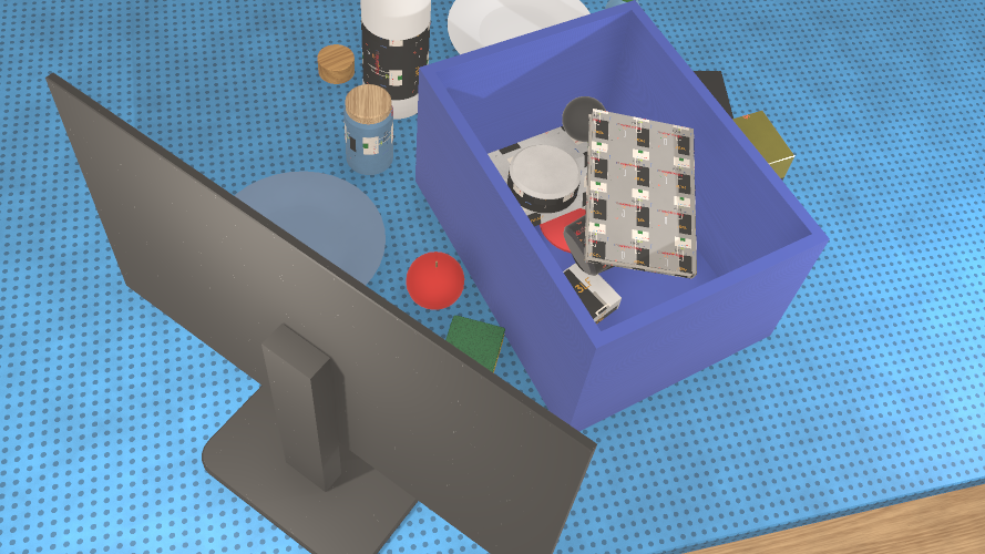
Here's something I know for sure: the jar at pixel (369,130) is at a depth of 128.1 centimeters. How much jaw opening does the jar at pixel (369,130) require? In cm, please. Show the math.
Depth ≈ 128.1 cm (your figure)
Endpoints: (345, 129), (392, 129)
Span in pixels = 392 − 345 = 47 px
Focal length ≈ 1020 px
Physical span = depth × span in pixels ÷ focal length = 128.1 × 47 ÷ 1020 = 5.9 cm
